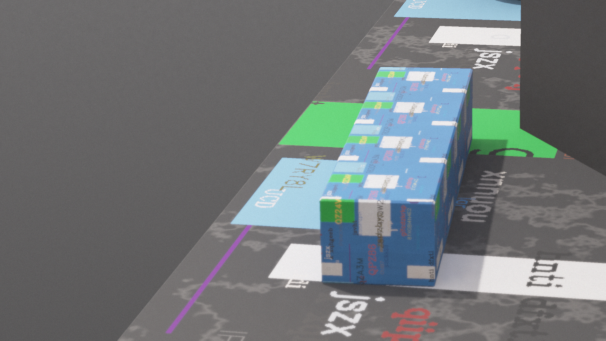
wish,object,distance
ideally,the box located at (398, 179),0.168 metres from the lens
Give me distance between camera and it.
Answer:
~0.753 metres
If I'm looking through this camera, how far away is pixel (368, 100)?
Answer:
~0.858 metres
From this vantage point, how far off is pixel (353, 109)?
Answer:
~0.968 metres
